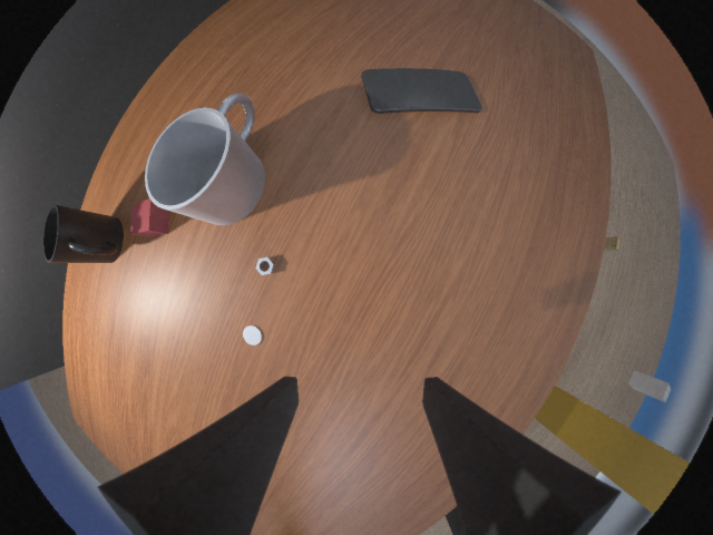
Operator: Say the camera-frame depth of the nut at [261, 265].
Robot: 8.7 in
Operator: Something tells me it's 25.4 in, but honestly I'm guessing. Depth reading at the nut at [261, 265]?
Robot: 8.7 in
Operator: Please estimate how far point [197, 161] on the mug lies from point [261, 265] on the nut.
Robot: 5.4 in
